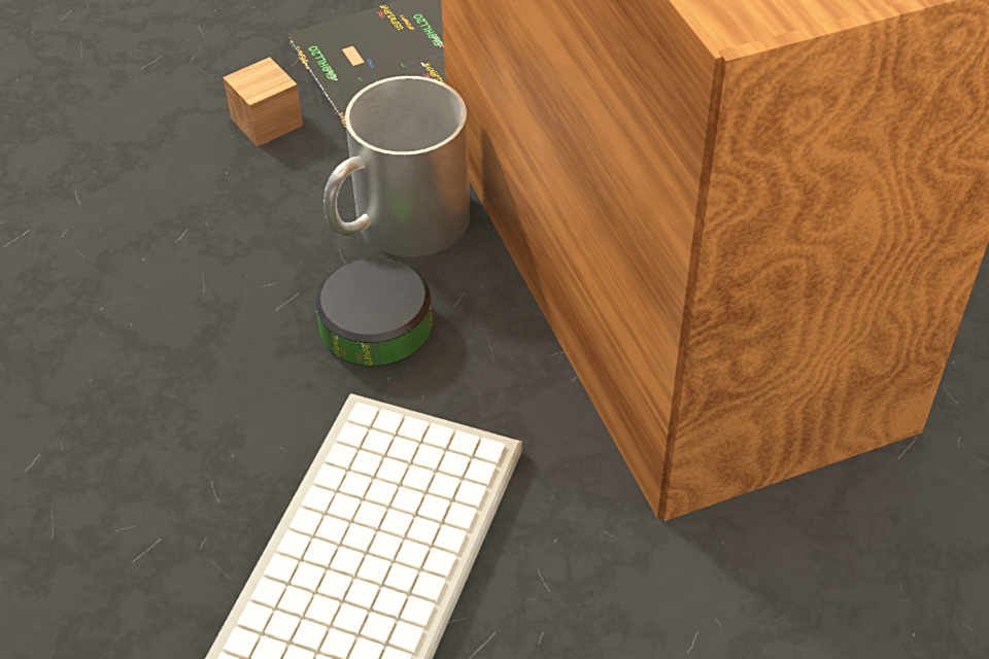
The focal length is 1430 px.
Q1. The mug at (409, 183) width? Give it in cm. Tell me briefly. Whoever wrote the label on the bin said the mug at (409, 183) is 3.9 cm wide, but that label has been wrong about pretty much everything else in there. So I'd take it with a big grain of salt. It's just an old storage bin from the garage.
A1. Probably around 10.1 cm.

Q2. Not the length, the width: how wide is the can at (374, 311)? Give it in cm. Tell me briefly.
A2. Close to 8.3 cm.

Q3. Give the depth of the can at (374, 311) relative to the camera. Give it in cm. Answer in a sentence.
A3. That's 104.5 cm.

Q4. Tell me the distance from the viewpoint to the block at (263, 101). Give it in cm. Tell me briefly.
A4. Somewhere near 119.3 cm.

